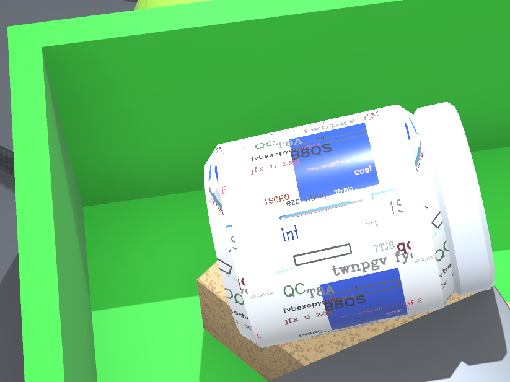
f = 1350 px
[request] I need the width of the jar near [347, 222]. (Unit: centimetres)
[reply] 9.4 cm
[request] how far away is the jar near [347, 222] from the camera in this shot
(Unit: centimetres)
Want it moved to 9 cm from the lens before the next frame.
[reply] 46.2 cm
